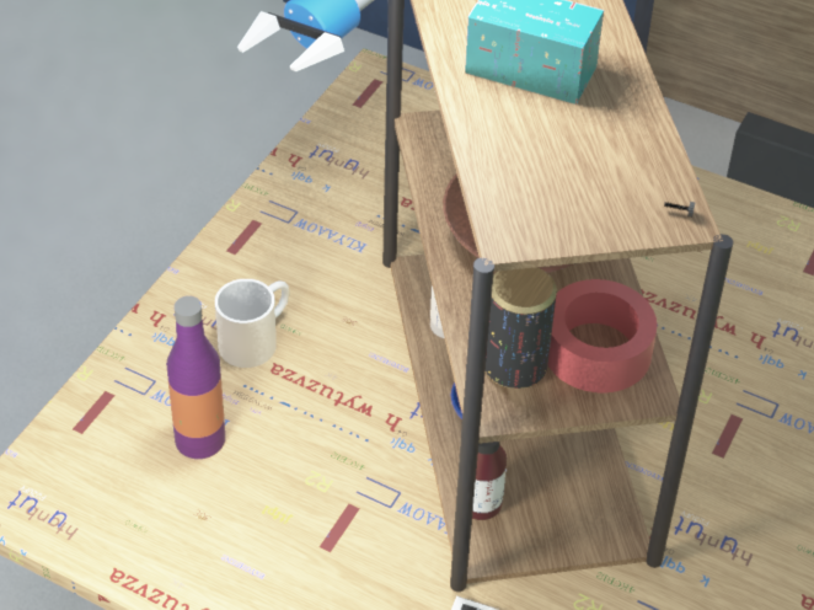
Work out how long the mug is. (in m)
0.11 m
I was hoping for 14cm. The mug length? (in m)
0.11 m
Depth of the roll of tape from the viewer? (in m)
1.68 m
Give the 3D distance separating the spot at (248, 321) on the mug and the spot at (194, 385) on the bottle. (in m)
0.16 m
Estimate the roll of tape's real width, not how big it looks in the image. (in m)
0.1 m
